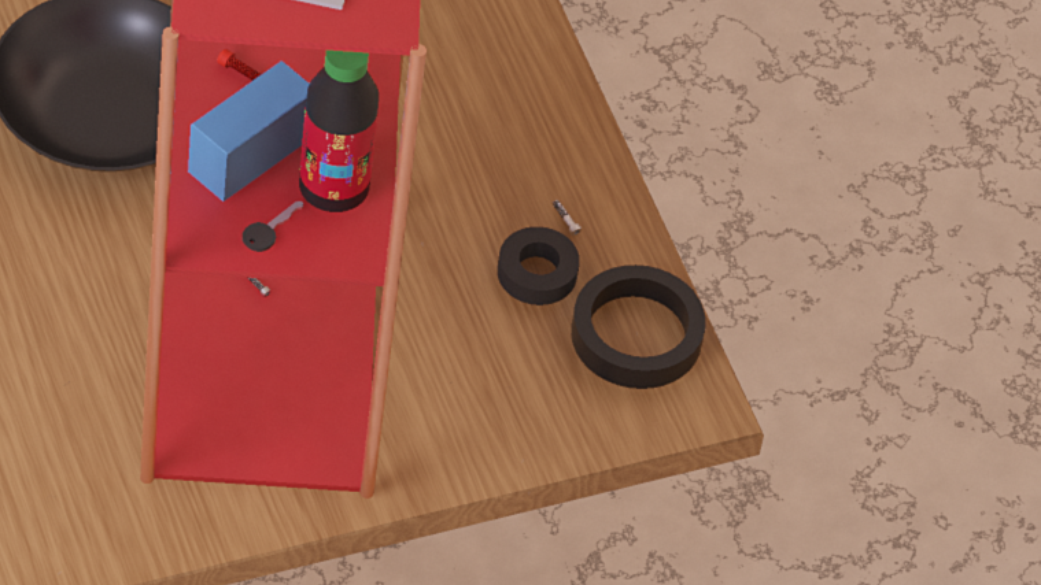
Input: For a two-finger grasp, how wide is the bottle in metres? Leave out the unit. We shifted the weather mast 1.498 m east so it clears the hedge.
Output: 0.05
